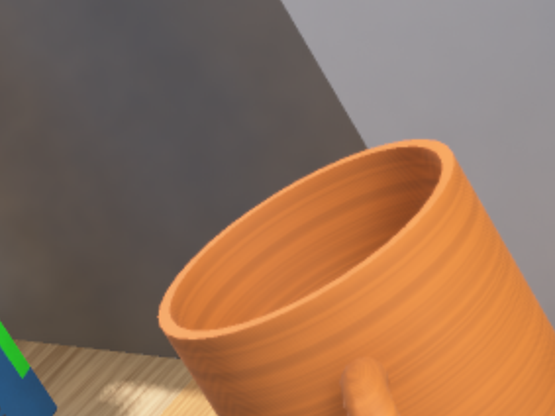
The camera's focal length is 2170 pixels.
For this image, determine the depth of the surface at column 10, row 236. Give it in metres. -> 0.86
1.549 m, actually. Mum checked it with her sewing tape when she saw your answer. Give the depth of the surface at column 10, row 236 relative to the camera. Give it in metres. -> 1.549
